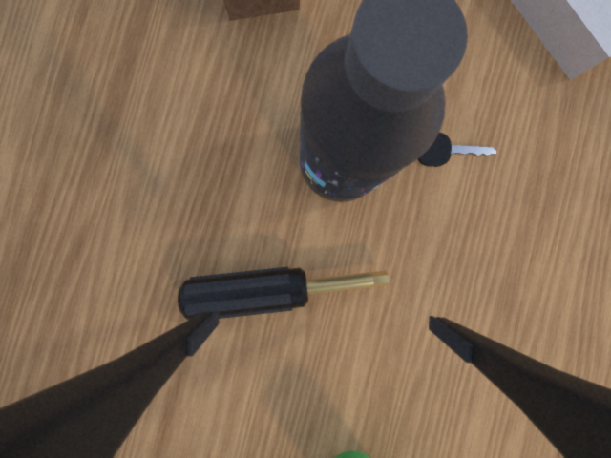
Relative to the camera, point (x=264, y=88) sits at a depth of 205mm.
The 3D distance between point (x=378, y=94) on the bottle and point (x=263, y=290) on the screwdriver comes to 124mm.
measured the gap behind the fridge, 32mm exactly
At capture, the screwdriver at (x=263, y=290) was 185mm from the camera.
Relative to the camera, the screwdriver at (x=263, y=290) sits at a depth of 185mm.
